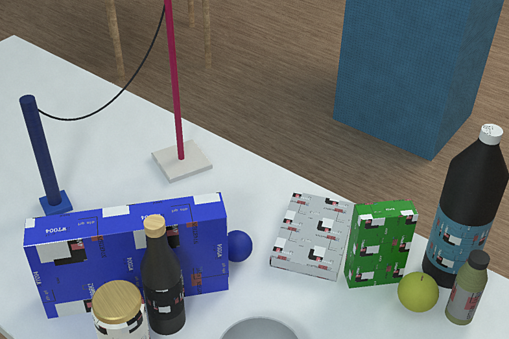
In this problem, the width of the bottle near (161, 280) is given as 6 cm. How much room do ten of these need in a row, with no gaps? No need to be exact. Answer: 60 cm
